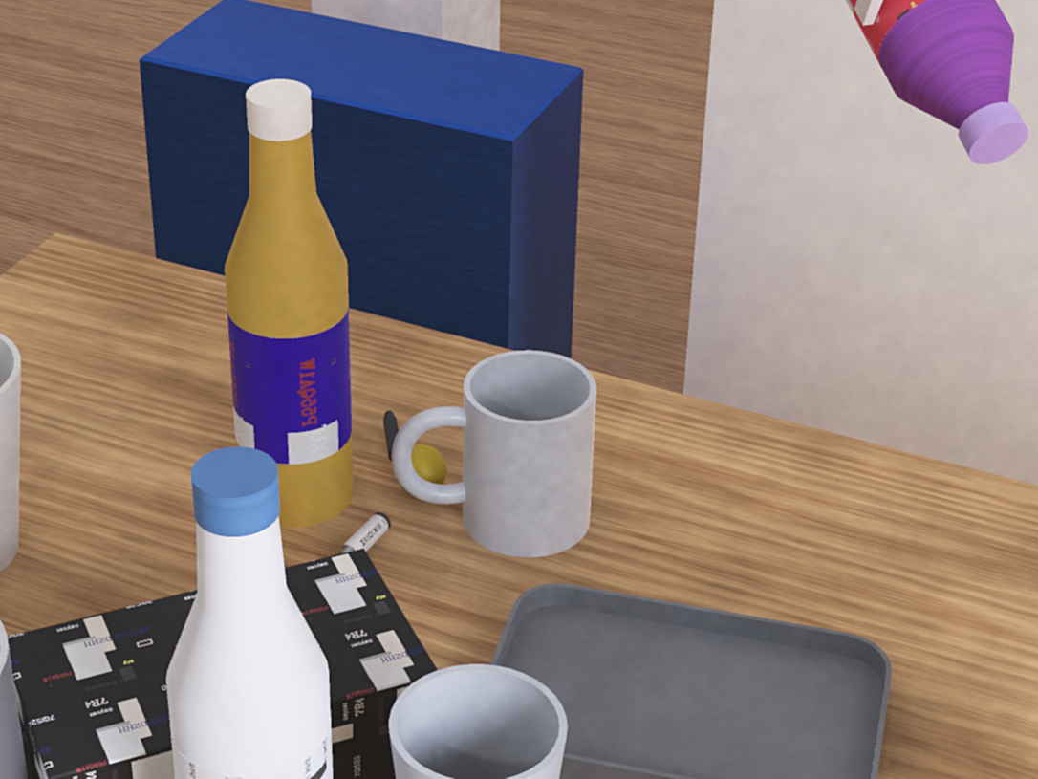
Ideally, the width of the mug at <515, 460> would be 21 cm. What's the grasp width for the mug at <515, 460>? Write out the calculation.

Depth ≈ 104.1 cm
Edge pixels: (393, 447), (591, 457)
Size in pixels = √((591 − 393)² + (457 − 447)²) = 198 px
Focal length ≈ 2100 px
Physical size = depth × size in pixels / focal length = 104.1 × 198 / 2100 = 9.8 cm
